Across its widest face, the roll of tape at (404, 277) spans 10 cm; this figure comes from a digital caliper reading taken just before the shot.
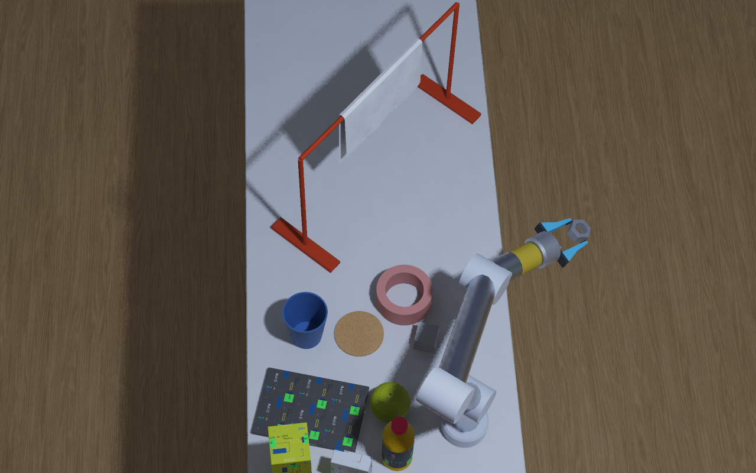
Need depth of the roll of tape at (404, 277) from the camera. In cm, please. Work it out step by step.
Real span = 10.0 cm (your figure)
Edges: (376, 295), (432, 295)
Span in pixels = 432 - 376 = 56 px
Focal length ≈ 1450 px
Distance = focal length × real span / span in pixels = 1450 × 10.0 / 56 = 258.9 cm
